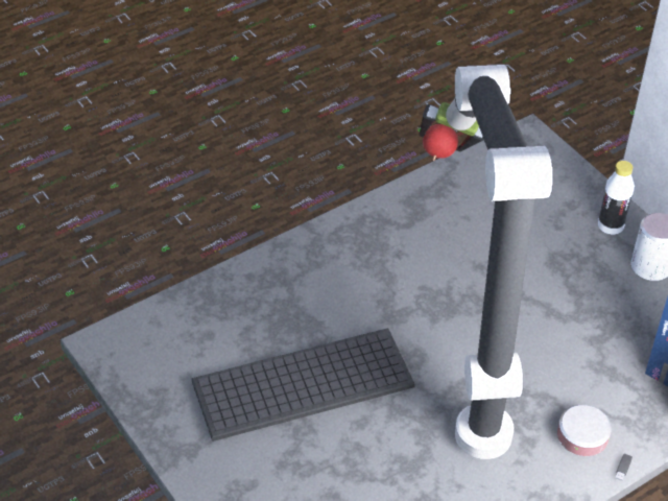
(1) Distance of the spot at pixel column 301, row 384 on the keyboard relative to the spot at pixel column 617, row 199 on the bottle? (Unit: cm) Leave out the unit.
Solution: 69
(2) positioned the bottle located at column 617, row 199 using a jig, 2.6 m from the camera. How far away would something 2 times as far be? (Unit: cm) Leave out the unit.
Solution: 520
